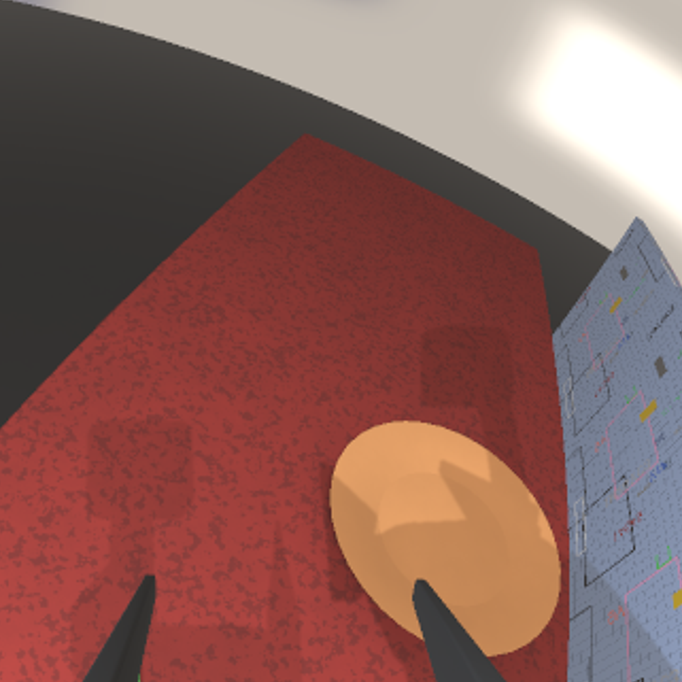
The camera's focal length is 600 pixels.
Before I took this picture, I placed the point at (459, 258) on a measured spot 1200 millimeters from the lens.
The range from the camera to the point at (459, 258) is 1200 millimeters.
